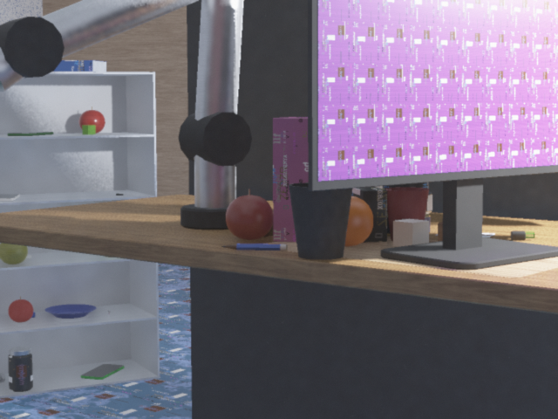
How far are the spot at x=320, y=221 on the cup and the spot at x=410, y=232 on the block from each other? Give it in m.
0.18 m
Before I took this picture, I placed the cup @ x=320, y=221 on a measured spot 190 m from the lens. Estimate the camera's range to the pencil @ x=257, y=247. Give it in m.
1.56 m
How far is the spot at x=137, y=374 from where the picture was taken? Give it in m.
3.34 m
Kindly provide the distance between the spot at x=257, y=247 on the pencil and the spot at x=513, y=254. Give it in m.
0.36 m
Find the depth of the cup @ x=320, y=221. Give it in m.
That 190 m doesn't fit this picture. I'd estimate 1.46 m.
